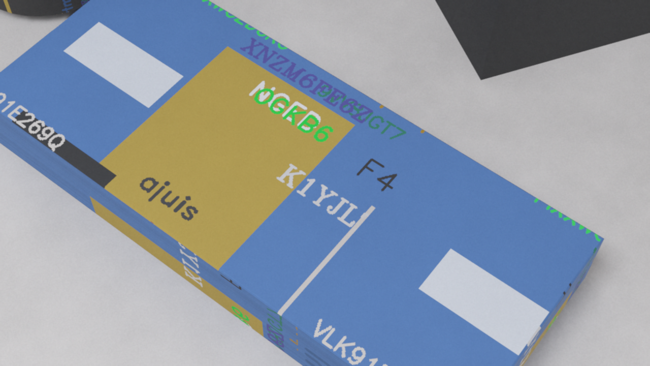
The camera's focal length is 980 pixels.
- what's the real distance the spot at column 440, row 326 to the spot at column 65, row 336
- Approx. 153 mm.
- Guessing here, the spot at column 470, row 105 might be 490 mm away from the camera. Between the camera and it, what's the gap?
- Approx. 465 mm.
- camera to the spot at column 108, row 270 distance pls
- Approx. 414 mm.
